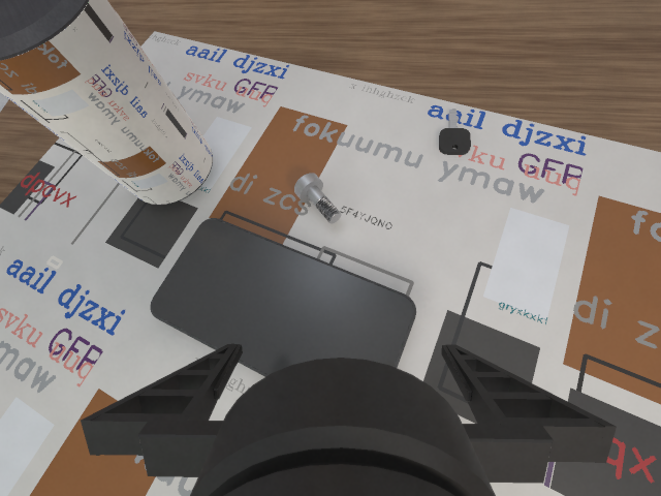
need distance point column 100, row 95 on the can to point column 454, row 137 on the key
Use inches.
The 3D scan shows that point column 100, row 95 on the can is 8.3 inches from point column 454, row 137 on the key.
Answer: That's given as 8.3 inches.
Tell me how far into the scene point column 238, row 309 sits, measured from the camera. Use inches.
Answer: Depth: 7.5 inches.
